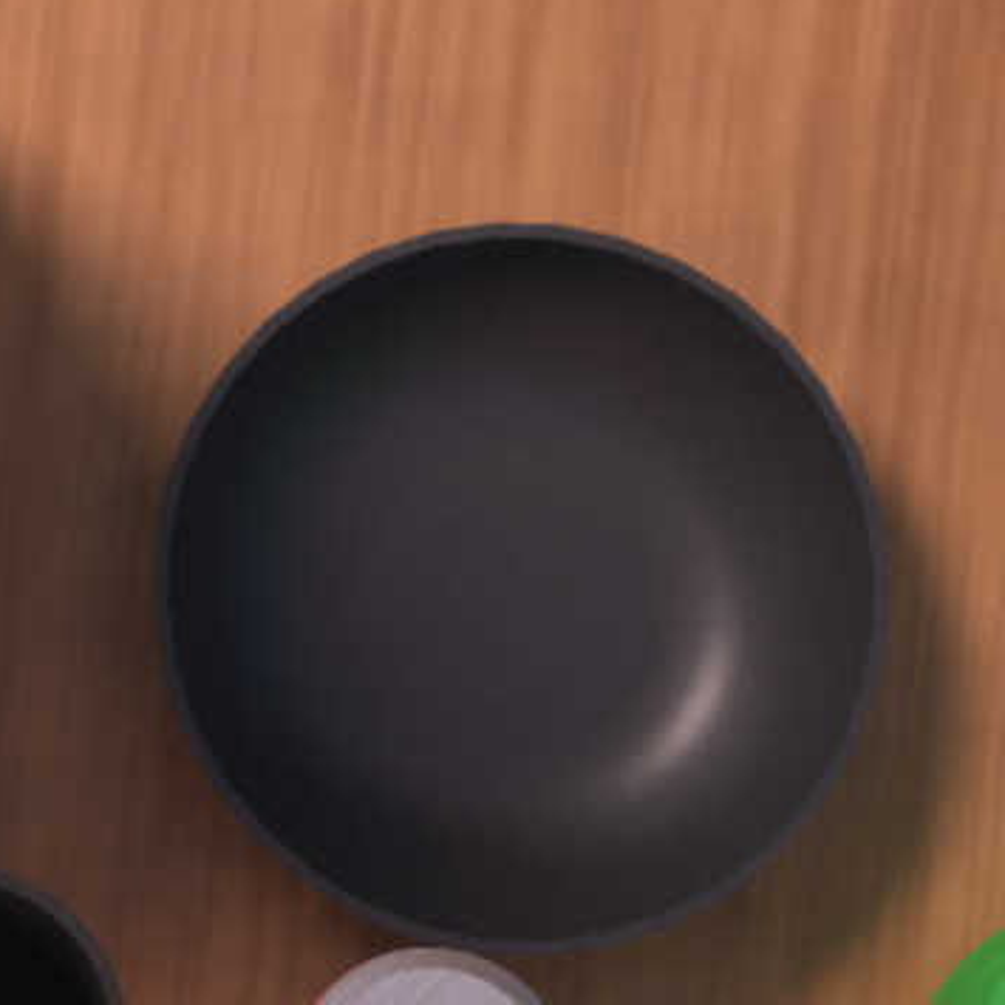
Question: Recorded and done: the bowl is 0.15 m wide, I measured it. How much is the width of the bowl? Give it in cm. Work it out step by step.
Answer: Actual size = 15.0 cm (given)
There's nothing to calculate: the width is 15.0 cm.
